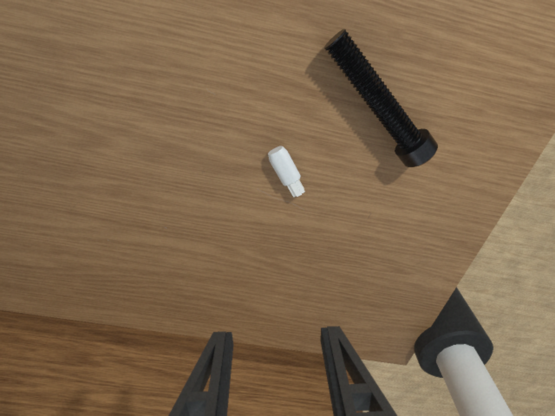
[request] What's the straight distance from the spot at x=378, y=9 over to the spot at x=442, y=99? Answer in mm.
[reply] 91 mm
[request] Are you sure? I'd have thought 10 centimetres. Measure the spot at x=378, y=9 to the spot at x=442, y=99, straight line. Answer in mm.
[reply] 91 mm
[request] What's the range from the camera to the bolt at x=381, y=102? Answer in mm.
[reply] 266 mm
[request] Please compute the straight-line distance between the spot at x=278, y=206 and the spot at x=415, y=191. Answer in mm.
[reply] 132 mm
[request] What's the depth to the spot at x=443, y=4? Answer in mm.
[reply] 253 mm
